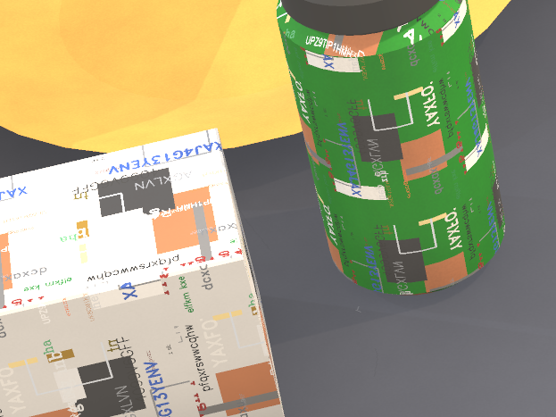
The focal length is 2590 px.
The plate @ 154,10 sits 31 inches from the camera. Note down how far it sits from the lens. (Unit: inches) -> 31 inches
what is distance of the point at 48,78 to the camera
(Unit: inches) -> 30.1 inches
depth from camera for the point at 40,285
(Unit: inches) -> 24.2 inches
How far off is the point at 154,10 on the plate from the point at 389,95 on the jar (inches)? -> 7 inches
